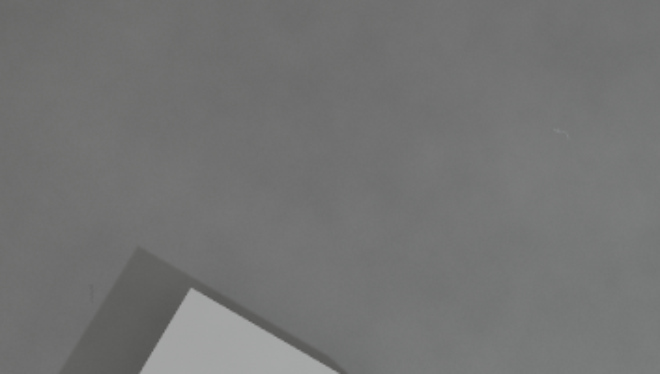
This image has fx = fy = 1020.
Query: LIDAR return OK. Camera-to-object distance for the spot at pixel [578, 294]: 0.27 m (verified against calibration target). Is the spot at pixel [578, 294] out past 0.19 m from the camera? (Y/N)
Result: Y.
